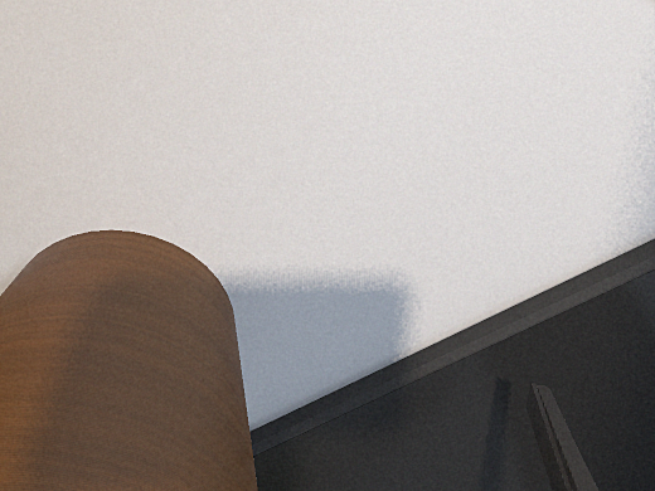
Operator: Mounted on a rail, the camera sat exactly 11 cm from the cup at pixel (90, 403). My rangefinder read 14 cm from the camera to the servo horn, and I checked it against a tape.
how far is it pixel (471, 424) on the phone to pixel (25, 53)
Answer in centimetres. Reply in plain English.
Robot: 13 cm
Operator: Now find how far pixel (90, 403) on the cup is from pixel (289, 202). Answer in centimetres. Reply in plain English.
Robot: 7 cm
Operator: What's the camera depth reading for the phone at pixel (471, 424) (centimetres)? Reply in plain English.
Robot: The depth is 19 cm.
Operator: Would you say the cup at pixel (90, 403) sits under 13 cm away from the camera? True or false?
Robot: True.
